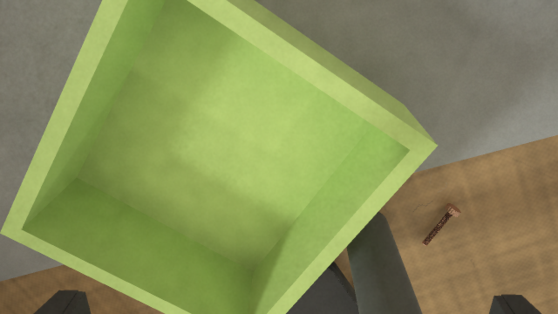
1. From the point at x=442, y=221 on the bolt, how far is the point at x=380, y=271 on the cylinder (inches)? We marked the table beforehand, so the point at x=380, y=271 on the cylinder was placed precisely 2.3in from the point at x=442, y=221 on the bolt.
2.3
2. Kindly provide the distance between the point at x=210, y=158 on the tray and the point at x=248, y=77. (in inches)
1.7
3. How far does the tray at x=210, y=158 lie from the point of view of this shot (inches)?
7.6
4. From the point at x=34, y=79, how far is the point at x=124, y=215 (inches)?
2.9
